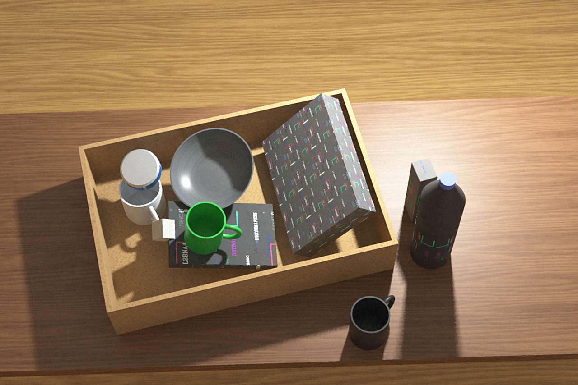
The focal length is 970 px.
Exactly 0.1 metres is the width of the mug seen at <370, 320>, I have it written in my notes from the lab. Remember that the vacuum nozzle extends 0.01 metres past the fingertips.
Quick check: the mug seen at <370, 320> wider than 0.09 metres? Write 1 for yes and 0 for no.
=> 1
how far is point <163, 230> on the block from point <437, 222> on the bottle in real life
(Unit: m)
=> 0.7 metres
